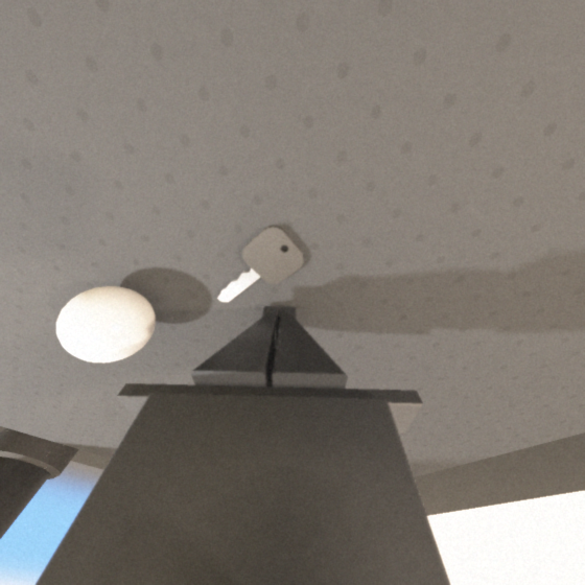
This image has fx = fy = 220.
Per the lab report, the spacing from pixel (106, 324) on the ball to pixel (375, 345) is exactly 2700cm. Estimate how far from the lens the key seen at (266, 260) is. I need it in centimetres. 11.1cm
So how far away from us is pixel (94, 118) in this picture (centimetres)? 8.5cm
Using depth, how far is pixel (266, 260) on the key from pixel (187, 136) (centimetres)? 6cm
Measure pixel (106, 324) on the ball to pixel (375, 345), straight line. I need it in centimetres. That 2700cm doesn't fit this picture. I'd estimate 15.2cm.
